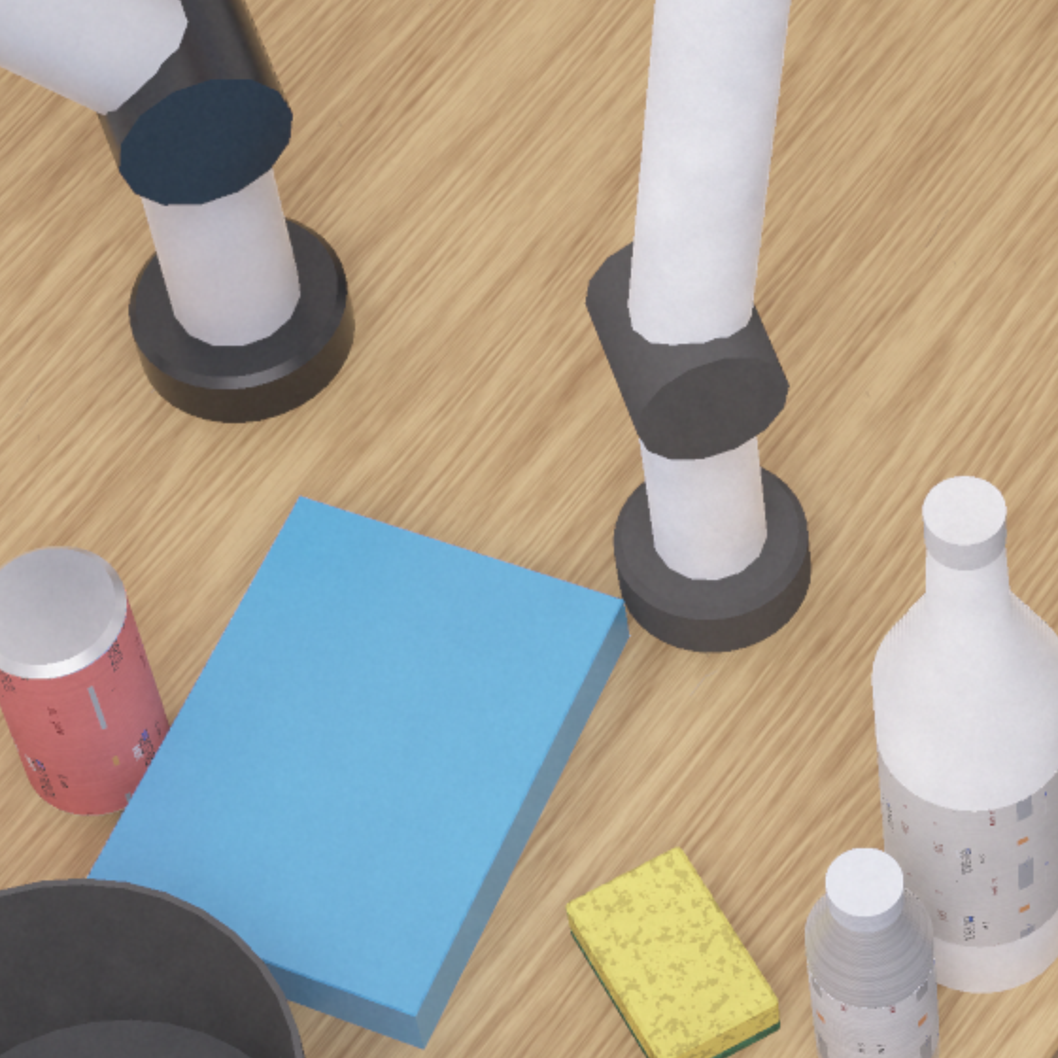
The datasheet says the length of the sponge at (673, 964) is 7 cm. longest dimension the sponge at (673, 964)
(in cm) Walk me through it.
Real size = 7.0 cm (as stated)
No estimate is needed, so the answer is 7.0 cm.
